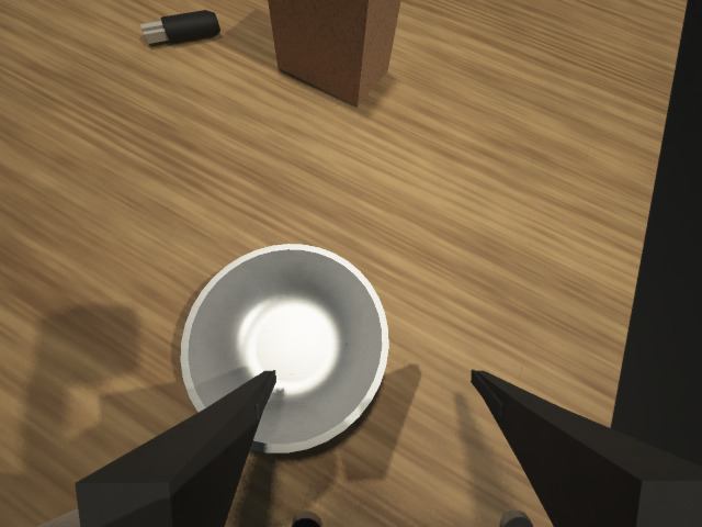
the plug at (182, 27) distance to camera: 235 mm
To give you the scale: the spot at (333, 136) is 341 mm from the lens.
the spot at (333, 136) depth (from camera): 341 mm
